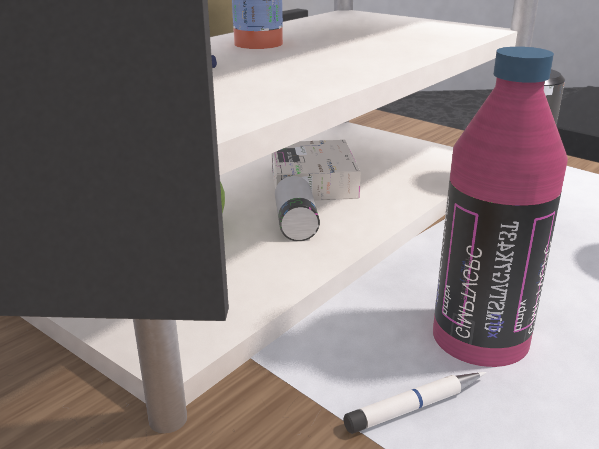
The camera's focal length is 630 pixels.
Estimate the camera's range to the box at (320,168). roughly 58.5 cm
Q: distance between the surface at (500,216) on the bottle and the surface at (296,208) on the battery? roughly 18.9 cm
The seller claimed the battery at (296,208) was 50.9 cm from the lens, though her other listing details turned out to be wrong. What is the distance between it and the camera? roughly 50.5 cm
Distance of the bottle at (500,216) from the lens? roughly 35.7 cm
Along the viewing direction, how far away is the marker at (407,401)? roughly 36.3 cm
